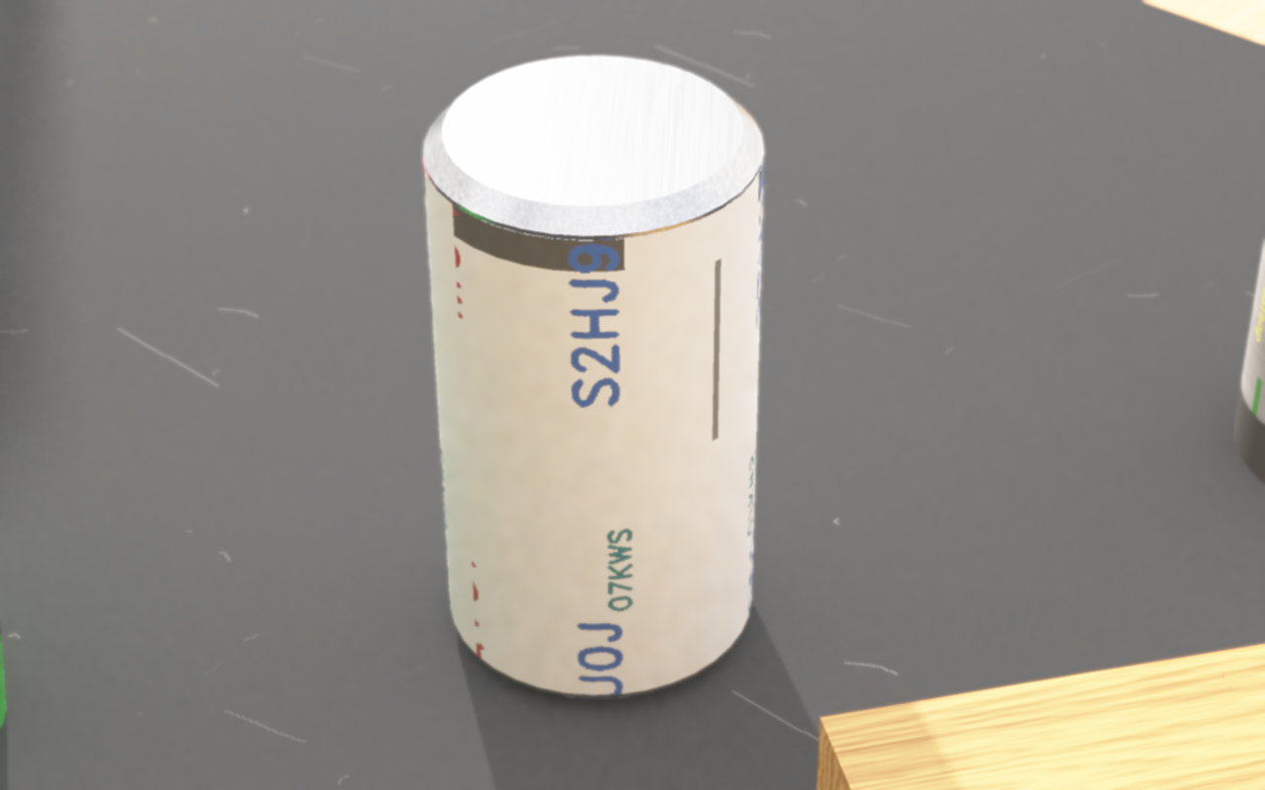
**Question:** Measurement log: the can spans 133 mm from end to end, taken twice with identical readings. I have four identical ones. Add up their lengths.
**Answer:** 532 mm

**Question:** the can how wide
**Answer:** 65 mm

